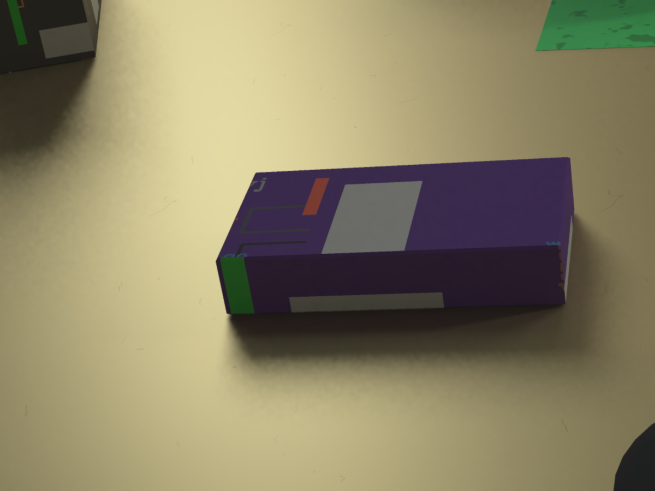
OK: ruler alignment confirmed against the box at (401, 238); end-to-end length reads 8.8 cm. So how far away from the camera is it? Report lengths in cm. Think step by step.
Real size = 8.8 cm (from the question)
Edges: (225, 240), (572, 230)
Size in pixels = sqrt((572 - 225)^2 + (240 - 230)^2) = 347 px
Focal length ≈ 1620 px
Distance from the camera = focal length * real size / size in pixels = 1620 * 8.8 / 347 = 41.1 cm
